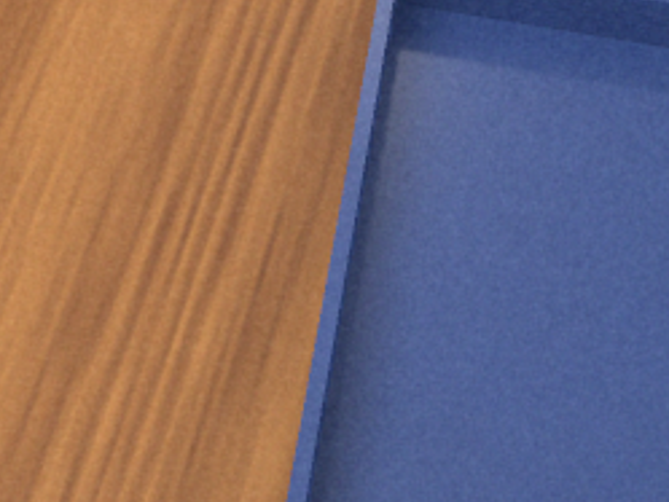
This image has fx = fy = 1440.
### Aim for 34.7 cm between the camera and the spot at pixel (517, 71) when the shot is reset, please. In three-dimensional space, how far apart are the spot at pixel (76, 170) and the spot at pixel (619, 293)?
10.3 cm

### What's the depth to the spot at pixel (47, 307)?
26.2 cm

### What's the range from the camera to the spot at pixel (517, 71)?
28.5 cm

